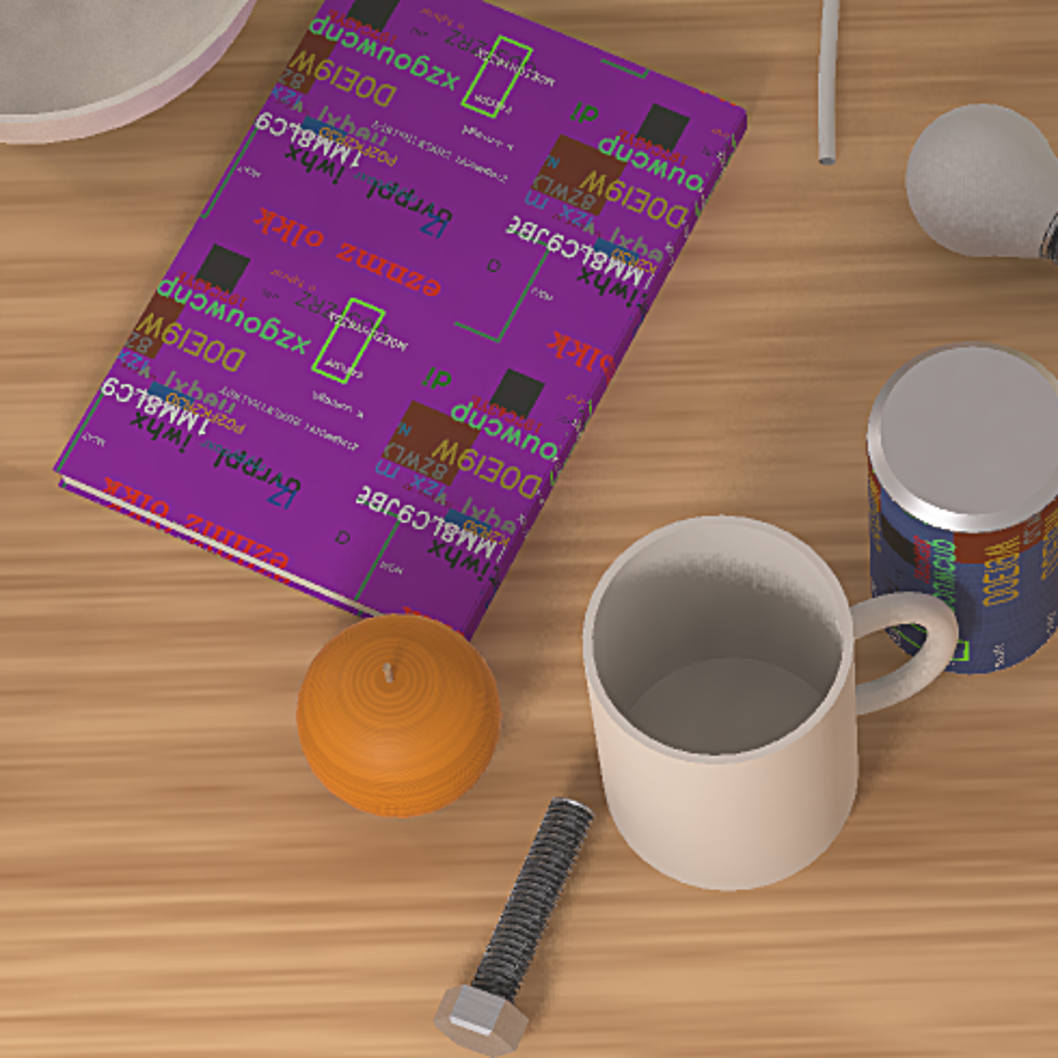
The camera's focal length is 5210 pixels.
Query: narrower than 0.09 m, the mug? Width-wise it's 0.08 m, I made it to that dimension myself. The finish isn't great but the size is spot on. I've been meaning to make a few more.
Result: yes
